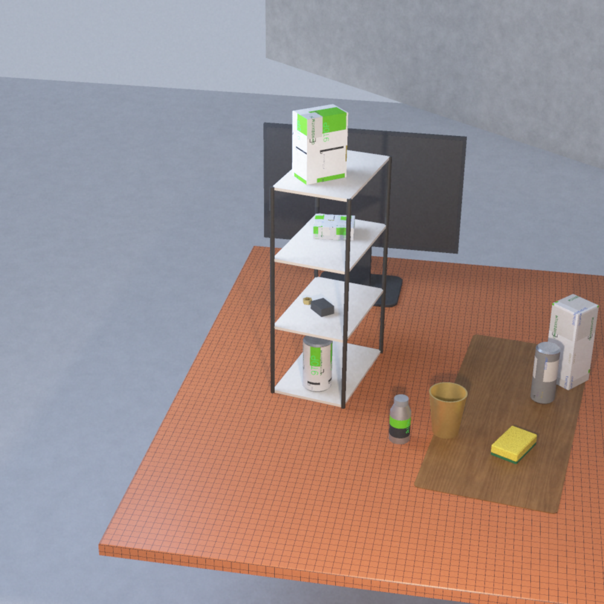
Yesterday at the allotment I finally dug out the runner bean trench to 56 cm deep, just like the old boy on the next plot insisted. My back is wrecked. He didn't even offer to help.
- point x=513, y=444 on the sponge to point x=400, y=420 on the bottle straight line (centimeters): 24
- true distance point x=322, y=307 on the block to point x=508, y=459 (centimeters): 53
